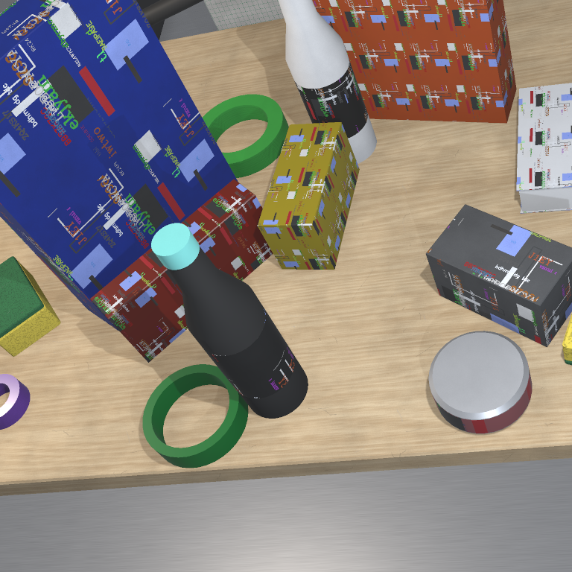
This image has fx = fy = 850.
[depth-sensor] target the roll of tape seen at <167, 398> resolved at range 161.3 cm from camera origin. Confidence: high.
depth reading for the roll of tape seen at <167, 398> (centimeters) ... 161.3
